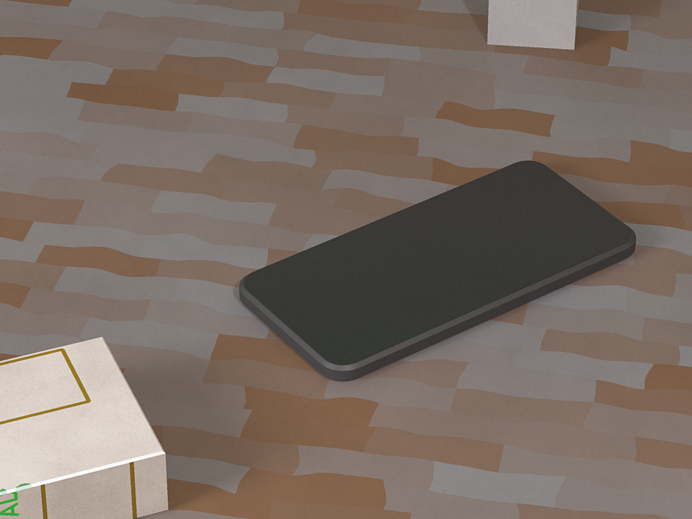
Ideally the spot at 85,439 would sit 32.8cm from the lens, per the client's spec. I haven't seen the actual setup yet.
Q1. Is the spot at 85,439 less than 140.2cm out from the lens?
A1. yes

